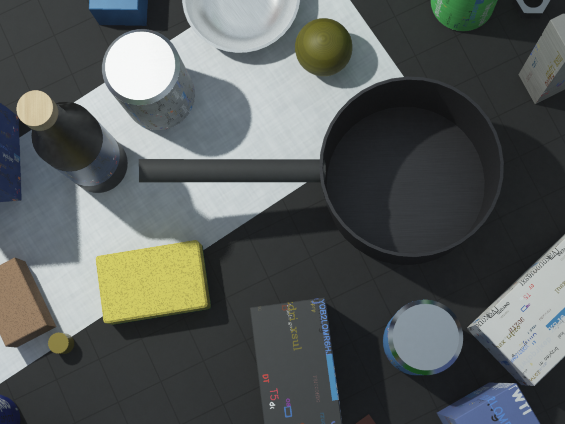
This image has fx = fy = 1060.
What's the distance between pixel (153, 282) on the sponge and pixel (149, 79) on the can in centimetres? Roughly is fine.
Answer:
Roughly 20 cm.
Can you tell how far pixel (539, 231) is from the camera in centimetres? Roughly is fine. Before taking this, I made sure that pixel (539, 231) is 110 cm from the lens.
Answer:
110 cm.
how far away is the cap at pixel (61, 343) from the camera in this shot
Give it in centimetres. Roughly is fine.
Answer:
Roughly 109 cm.
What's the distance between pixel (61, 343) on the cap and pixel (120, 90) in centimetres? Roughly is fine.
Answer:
Roughly 27 cm.
